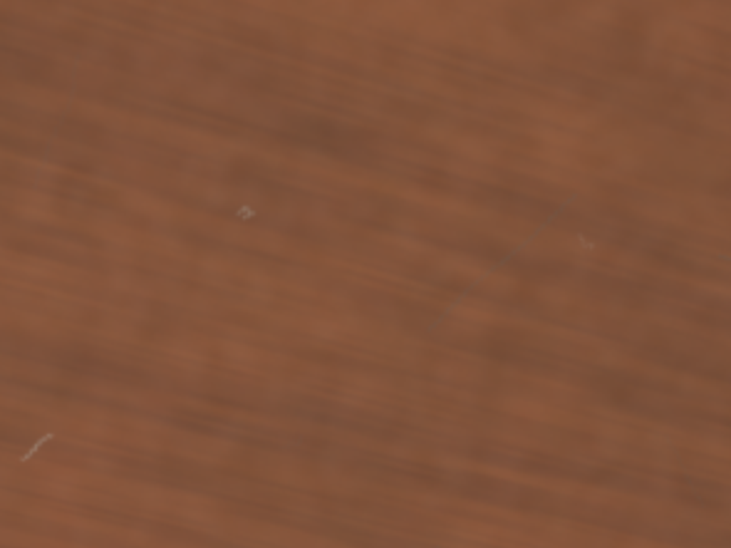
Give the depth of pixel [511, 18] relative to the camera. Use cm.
roughly 18 cm
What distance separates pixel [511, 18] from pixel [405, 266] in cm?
roughly 4 cm
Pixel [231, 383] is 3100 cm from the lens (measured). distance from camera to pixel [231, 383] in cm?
3100 cm can't be right. It looks like about 21 cm.
